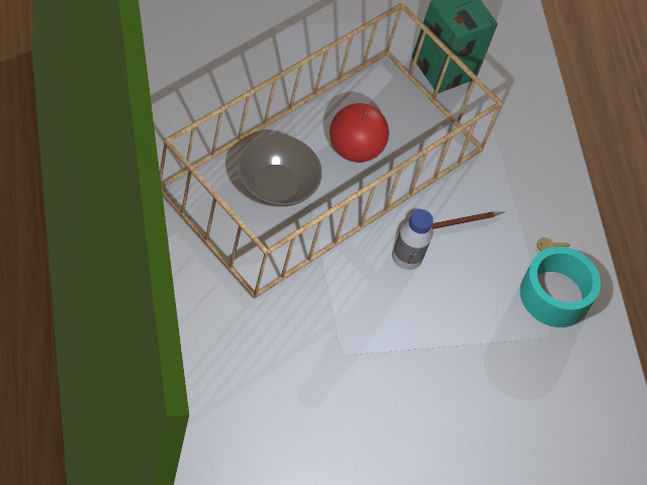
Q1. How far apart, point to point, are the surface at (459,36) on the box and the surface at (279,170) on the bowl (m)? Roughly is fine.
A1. 0.3

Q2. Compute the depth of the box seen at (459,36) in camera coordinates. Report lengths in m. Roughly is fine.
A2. 2.4

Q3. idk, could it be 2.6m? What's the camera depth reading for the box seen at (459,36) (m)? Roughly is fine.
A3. 2.4

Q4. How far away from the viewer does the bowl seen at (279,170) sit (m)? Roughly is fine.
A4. 2.4

